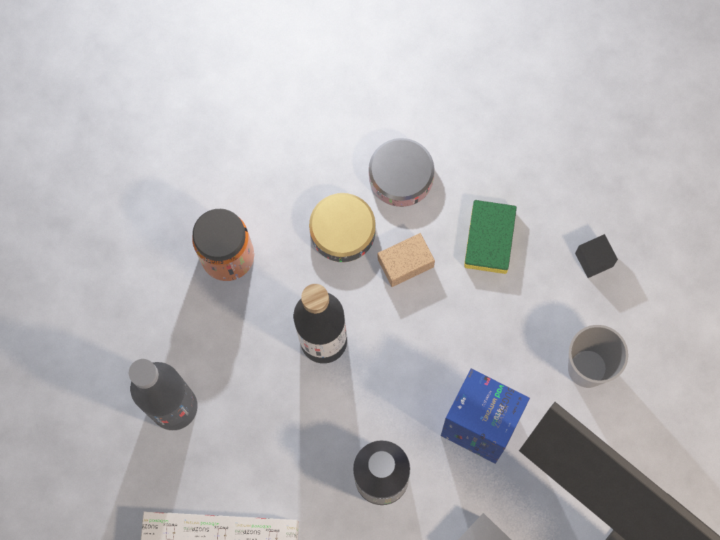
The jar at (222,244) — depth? roughly 1.66 m
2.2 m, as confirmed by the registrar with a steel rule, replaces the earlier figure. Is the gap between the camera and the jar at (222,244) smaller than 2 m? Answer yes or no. no
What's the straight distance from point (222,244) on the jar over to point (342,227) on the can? roughly 0.22 m
